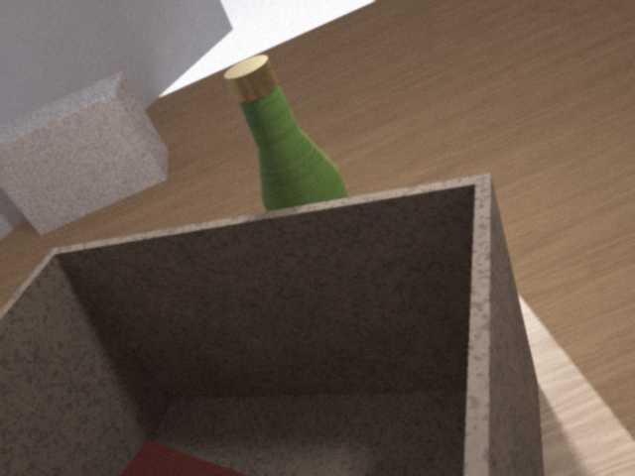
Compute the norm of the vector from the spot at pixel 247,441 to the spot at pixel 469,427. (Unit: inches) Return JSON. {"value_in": 10.9}
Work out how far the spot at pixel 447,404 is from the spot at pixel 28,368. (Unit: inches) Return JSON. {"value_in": 10.8}
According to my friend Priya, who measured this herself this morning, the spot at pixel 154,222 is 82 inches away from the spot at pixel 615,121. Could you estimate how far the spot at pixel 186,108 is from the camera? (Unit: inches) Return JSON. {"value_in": 161.1}
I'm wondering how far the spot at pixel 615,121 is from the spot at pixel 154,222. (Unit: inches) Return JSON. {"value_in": 82}
